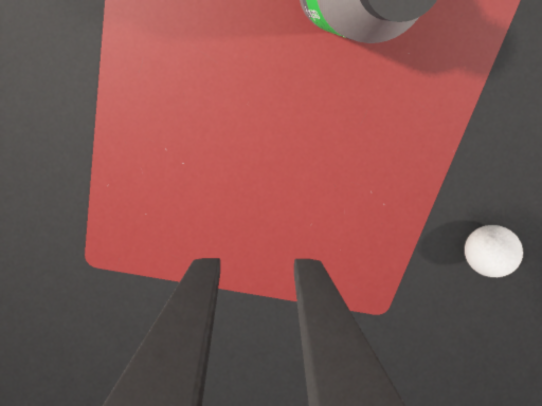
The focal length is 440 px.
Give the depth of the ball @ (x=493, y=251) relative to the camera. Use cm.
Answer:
31.9 cm
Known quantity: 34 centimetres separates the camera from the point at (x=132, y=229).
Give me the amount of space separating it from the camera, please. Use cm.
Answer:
34 cm
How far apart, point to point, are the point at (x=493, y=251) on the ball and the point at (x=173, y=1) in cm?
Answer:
28.2 cm
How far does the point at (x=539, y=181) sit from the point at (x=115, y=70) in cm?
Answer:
32.4 cm
